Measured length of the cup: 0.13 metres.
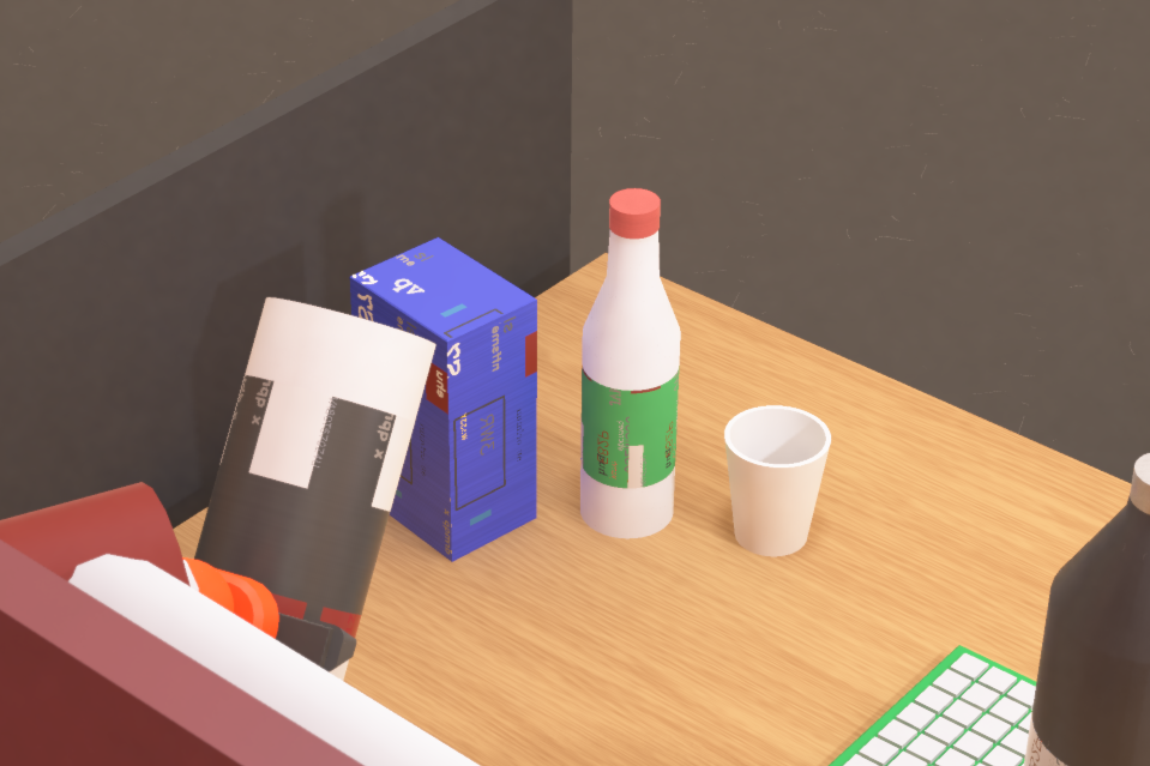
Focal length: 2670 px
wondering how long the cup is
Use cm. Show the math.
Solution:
True size ~ 13.0 cm, as given
So the length is 13.0 cm.
